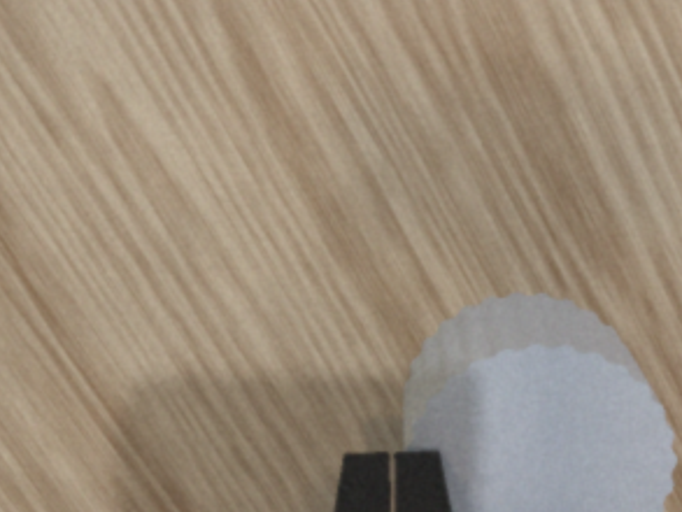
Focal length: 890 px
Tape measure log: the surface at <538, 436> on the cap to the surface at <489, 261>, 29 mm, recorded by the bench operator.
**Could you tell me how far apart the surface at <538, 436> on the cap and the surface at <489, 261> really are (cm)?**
2.9 centimetres

